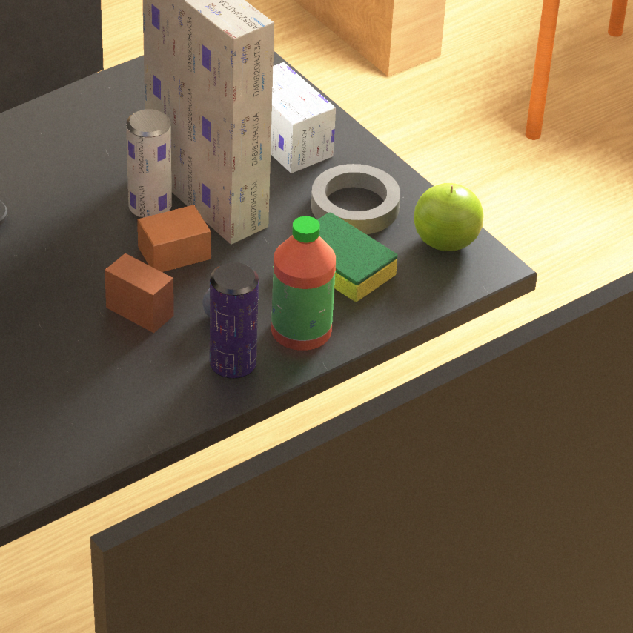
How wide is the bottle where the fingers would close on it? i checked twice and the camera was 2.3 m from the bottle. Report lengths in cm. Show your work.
Distance from the camera ≈ 230.0 cm (as stated)
Edges: (273, 282), (334, 284)
Apparent size = sqrt((334 - 273)^2 + (284 - 282)^2) = 61 px
Focal length ≈ 2060 px
Real size = distance from the camera * apparent size / focal length = 230.0 * 61 / 2060 = 6.8 cm
